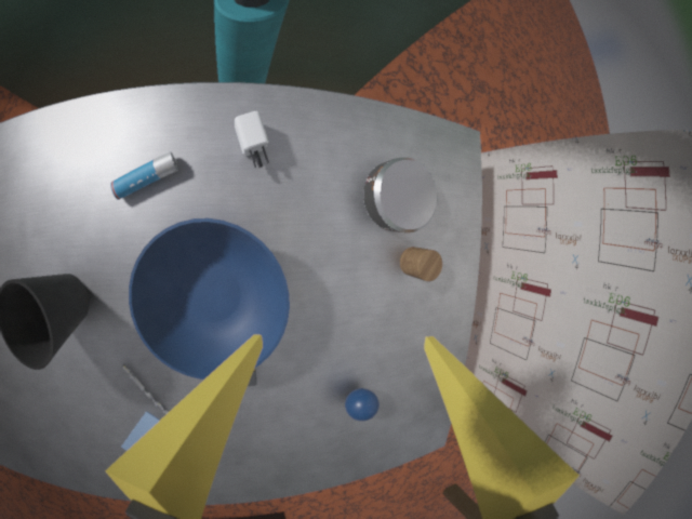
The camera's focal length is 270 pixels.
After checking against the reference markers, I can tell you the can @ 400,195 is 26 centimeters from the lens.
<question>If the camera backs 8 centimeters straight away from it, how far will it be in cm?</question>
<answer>34 centimeters</answer>
